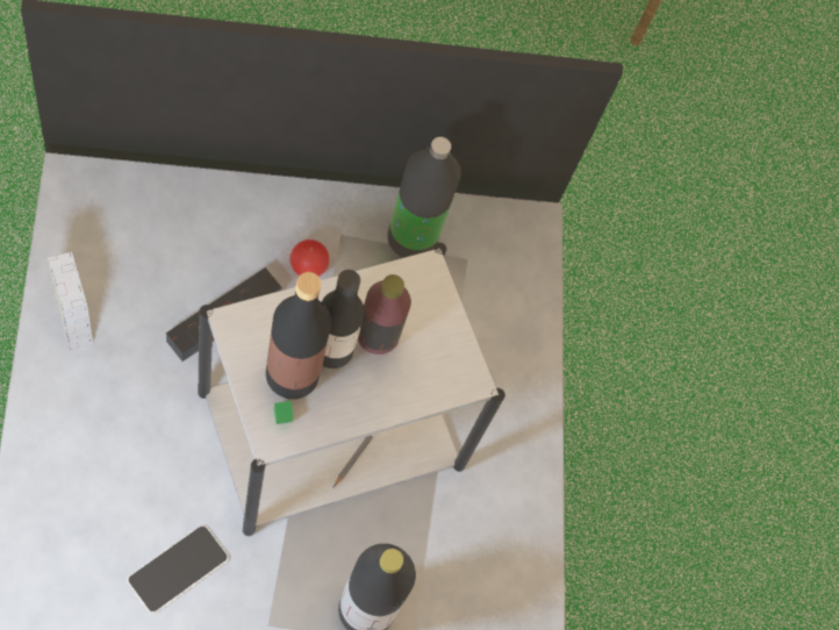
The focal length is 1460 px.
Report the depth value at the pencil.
around 2.34 m
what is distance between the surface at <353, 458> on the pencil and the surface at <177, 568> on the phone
around 0.33 m
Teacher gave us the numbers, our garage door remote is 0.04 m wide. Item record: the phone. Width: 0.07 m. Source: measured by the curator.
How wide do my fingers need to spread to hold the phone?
0.07 m
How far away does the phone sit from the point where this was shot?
around 2.18 m
